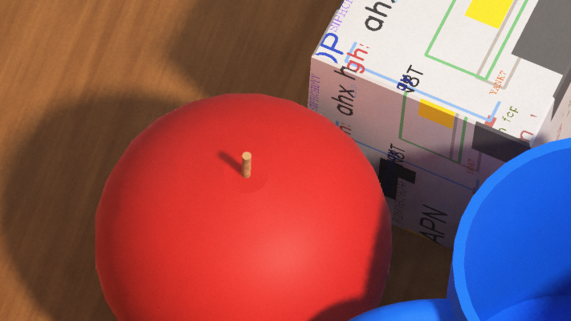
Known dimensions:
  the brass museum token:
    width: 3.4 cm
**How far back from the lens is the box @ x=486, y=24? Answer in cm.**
Approximately 105.9 cm.

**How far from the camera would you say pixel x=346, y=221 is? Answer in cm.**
It's about 103.6 cm away.

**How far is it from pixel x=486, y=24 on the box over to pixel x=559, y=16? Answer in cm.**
2.1 cm or so.

